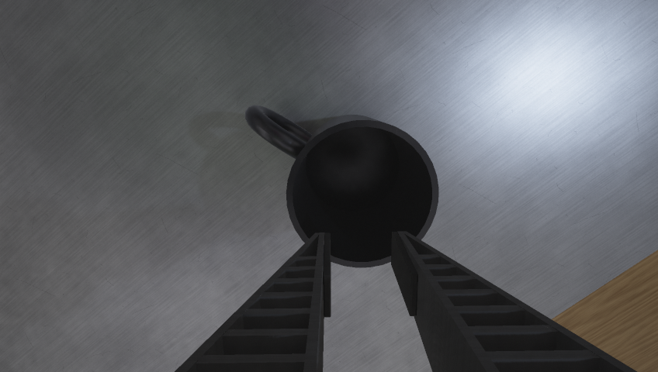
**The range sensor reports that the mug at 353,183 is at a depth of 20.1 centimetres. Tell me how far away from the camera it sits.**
20.1 centimetres

